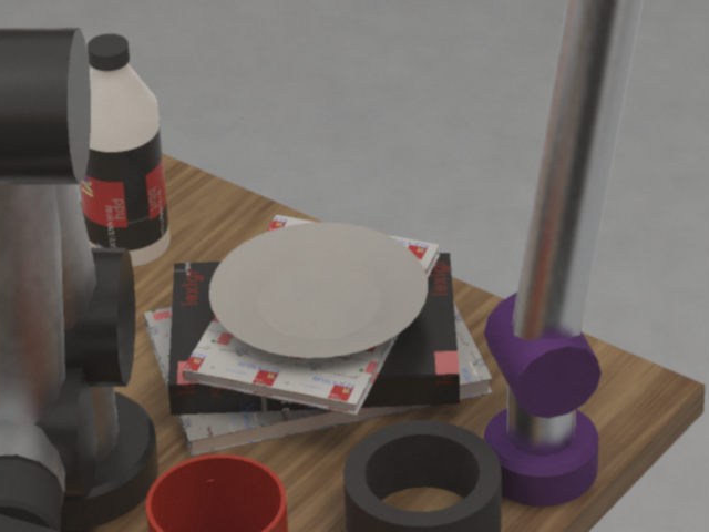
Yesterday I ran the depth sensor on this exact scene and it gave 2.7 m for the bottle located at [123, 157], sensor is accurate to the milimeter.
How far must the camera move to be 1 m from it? 1.7 m
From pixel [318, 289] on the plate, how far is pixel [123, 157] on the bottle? 0.24 m
